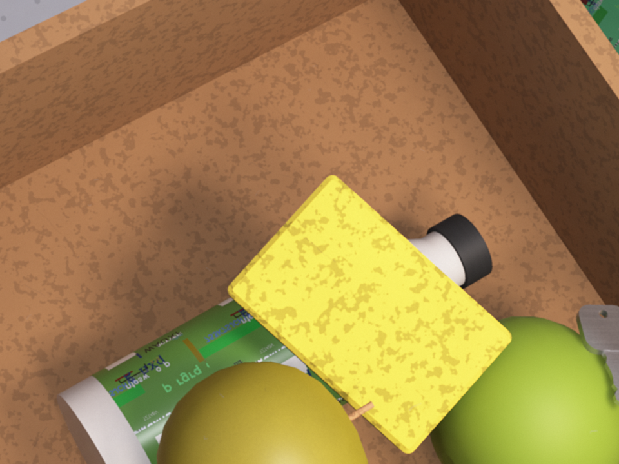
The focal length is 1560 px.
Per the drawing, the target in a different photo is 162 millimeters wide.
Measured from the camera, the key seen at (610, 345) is 622 millimeters away.
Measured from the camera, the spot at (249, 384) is 550 millimeters away.
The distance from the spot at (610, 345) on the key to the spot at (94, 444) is 207 millimeters.
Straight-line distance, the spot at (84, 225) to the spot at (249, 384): 164 millimeters.
